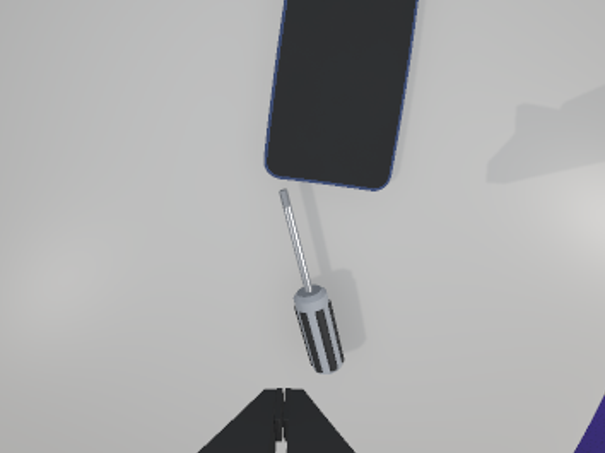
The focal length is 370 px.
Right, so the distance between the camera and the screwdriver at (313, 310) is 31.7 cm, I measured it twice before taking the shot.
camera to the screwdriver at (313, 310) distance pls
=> 31.7 cm.
